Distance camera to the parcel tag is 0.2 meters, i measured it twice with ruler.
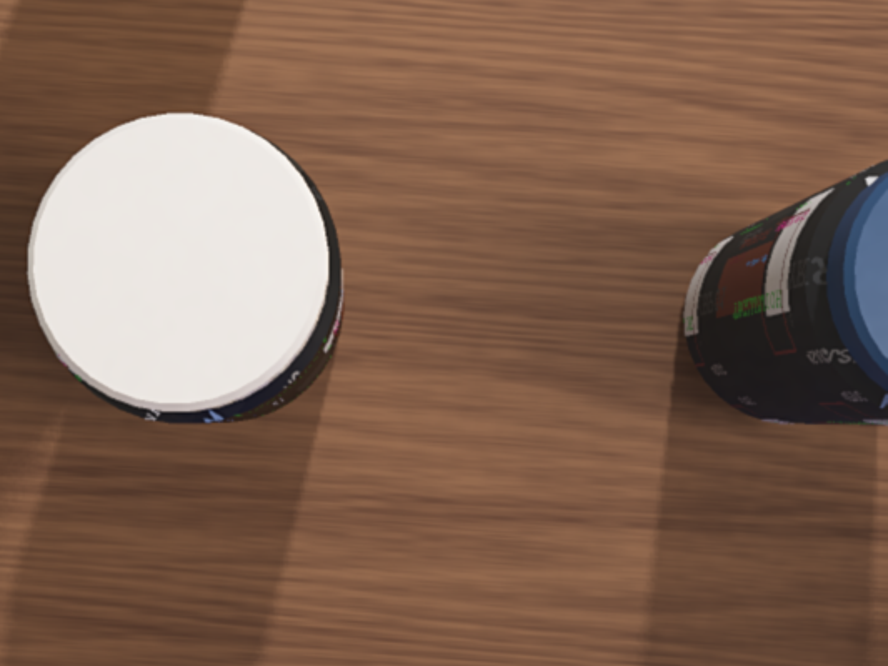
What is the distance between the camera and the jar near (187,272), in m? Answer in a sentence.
It's about 0.319 meters away.
